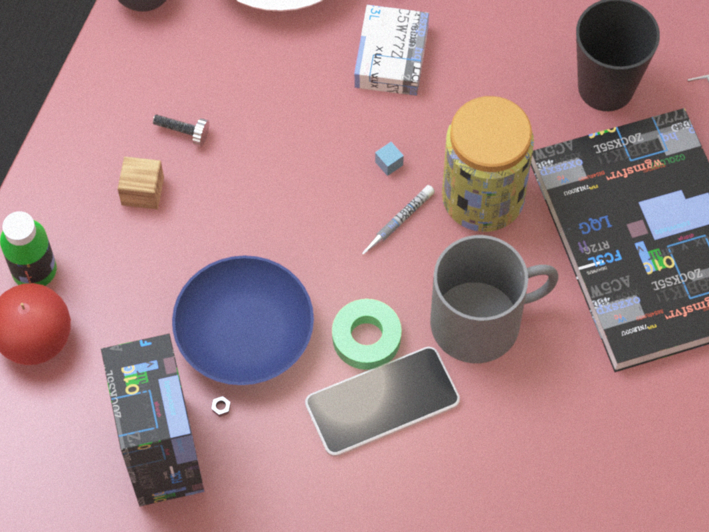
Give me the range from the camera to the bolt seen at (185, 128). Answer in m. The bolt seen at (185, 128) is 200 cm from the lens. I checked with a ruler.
2 meters
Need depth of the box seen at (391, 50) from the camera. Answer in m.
2.03 meters
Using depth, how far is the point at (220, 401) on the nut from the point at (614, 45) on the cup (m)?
0.57 meters
